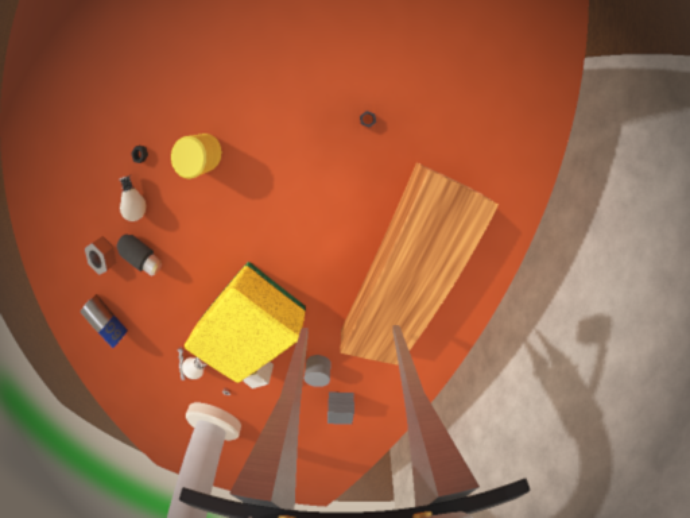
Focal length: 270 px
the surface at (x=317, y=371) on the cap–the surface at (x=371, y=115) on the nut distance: 21.7cm.
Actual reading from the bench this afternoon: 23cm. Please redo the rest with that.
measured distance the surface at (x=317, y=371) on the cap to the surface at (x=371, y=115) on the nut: 23cm.
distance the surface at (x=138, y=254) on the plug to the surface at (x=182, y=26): 19.6cm.
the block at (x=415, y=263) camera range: 18.1cm.
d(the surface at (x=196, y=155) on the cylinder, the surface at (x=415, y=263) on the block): 16.6cm.
